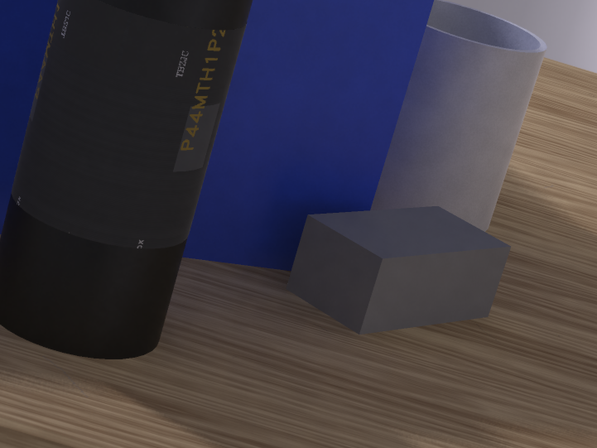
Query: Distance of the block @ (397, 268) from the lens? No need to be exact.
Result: 29 inches
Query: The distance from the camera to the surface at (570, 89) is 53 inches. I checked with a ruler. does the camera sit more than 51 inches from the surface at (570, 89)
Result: yes
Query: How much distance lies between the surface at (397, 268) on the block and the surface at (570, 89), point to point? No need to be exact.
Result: 22 inches
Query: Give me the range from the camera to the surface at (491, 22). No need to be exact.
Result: 40 inches
